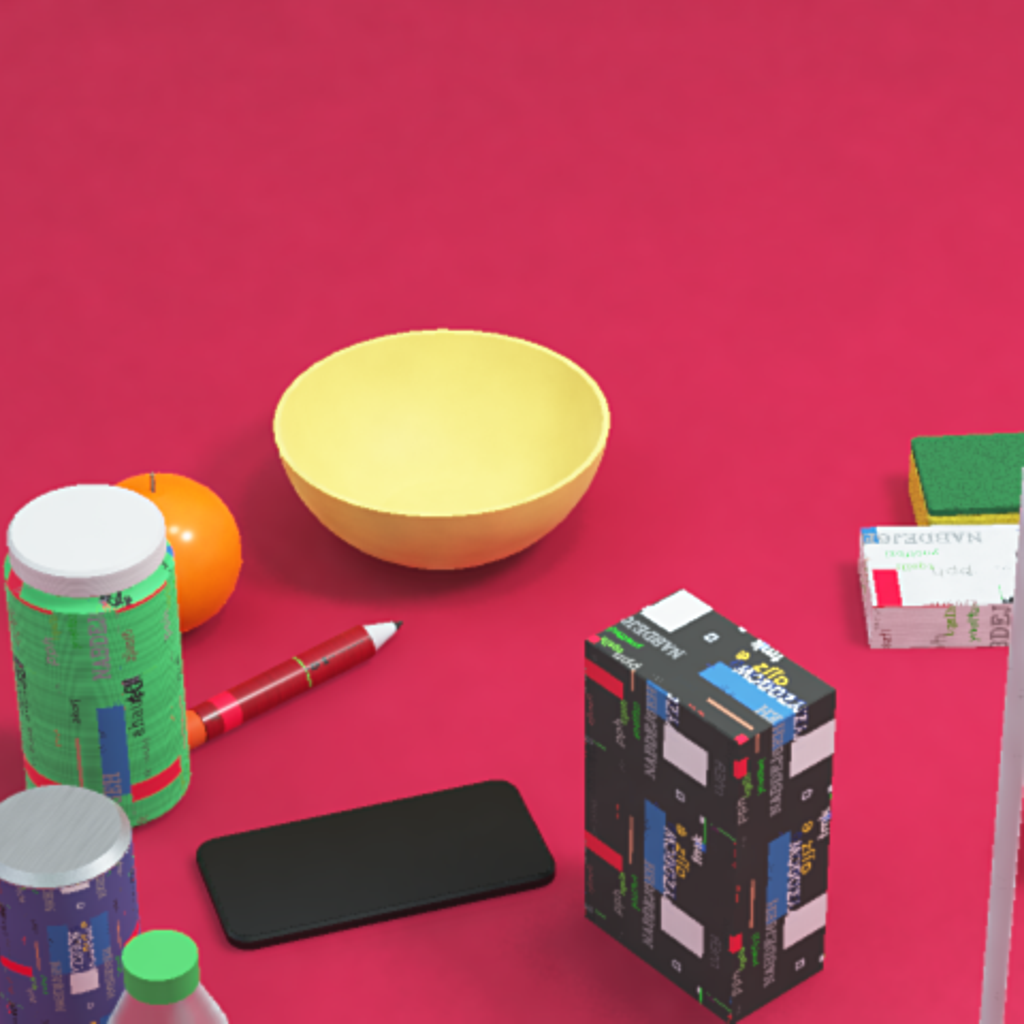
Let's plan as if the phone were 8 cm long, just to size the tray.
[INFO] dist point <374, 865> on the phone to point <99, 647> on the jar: 16 cm
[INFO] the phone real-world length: 15 cm
